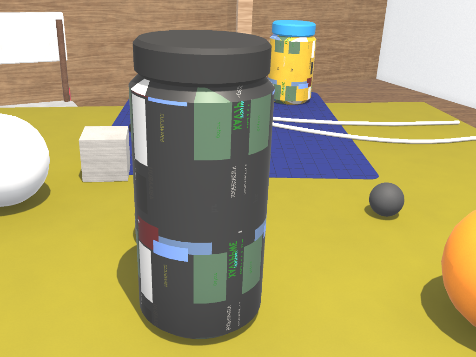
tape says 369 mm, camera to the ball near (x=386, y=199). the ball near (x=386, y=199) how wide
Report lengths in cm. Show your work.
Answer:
Distance: about 36.9 cm (as stated)
Endpoints: (369, 199), (404, 199)
Size in pixels = 404 - 369 = 35 px
Focal length: about 510 px
Actual size = distance * size in pixels / focal length = 36.9 * 35 / 510 = 2.5 cm
